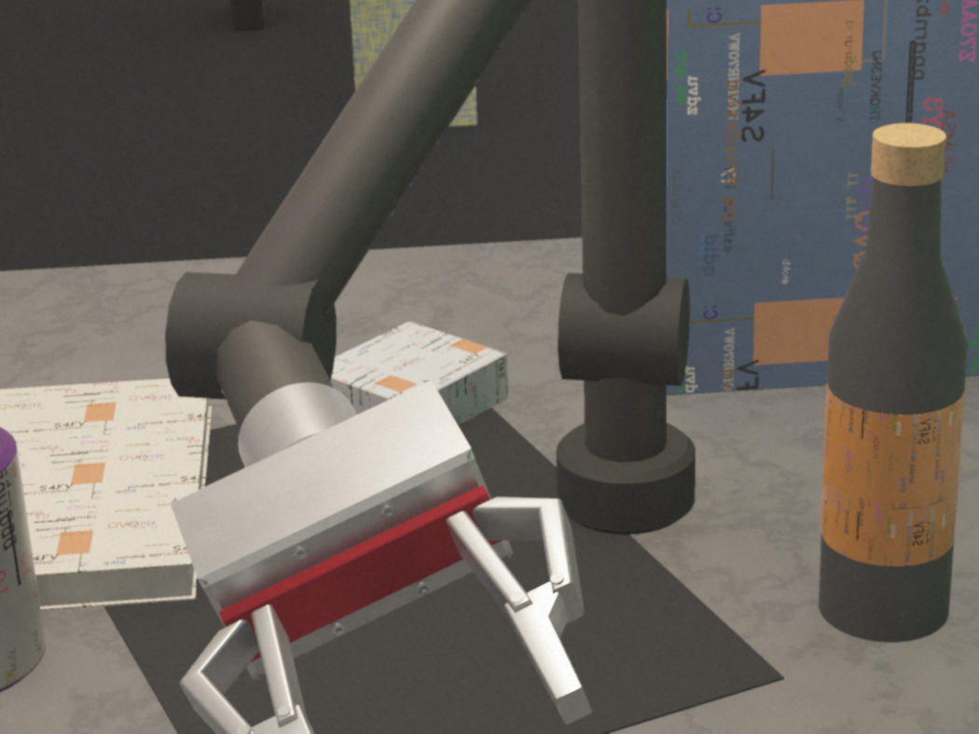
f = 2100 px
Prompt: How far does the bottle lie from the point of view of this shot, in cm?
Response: 90.3

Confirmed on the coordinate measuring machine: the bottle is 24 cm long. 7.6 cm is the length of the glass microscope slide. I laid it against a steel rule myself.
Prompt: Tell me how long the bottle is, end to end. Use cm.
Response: 24

